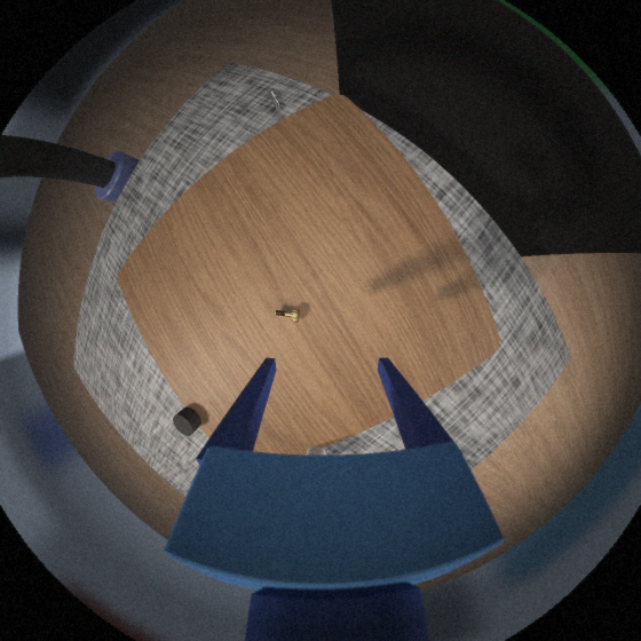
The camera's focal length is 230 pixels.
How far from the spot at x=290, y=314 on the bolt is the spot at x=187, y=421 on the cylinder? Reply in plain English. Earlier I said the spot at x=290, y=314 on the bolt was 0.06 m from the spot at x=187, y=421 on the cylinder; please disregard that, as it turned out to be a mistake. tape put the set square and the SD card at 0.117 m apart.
Taking depth into account, the spot at x=187, y=421 on the cylinder and the spot at x=290, y=314 on the bolt are 0.211 m apart.
